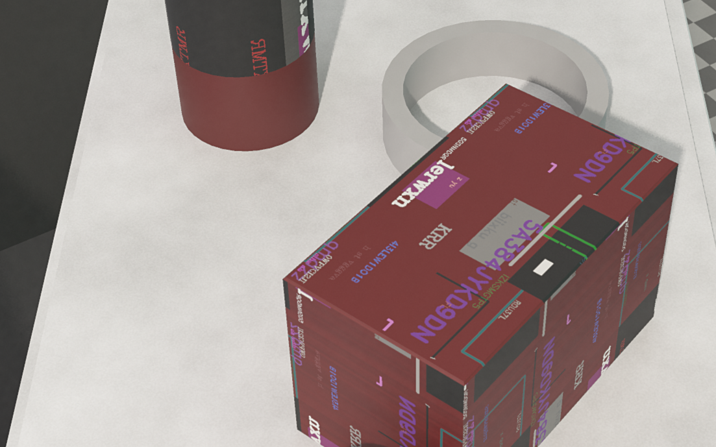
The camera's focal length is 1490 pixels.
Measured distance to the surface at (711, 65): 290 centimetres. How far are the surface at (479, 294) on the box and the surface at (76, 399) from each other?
Approximately 18.3 centimetres

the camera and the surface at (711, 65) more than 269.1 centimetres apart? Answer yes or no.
Yes

